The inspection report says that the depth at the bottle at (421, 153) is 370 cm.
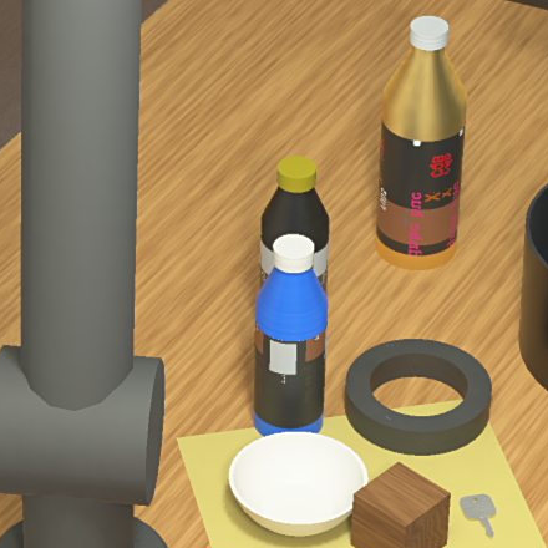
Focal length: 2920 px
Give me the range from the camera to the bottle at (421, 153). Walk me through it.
Depth ≈ 370.0 cm, as given
So the depth is 370.0 cm.
